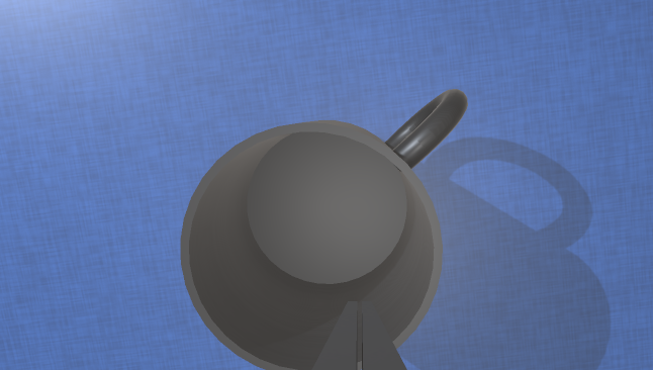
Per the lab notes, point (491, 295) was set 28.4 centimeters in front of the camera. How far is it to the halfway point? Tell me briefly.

That would be 14.2 centimeters.

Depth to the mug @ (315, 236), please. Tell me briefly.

The mug @ (315, 236) sits 28.1 centimeters from the camera.

